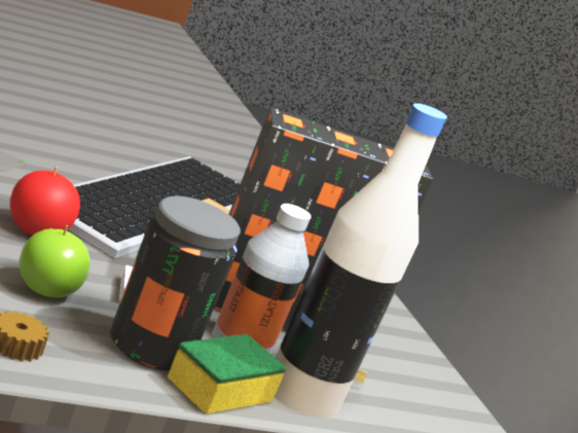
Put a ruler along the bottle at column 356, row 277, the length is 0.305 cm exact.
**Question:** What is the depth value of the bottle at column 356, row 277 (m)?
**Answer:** 1.019 metres

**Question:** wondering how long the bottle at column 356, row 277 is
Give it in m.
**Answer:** About 0.305 metres, going by the photo. Is 0.305 cm a typo?

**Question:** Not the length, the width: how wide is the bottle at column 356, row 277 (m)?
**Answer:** 0.074 metres

